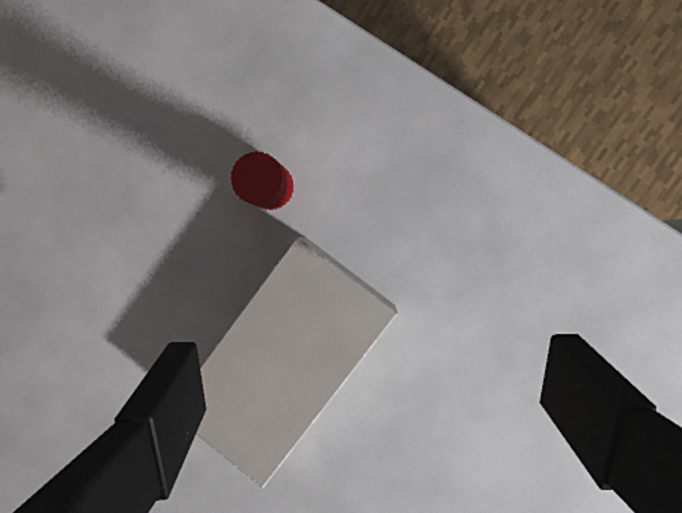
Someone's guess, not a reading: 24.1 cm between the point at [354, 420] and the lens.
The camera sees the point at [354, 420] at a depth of 21.1 cm.
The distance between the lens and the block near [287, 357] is 18.2 cm.
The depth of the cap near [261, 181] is 18.7 cm.
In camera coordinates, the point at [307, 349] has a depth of 18.1 cm.
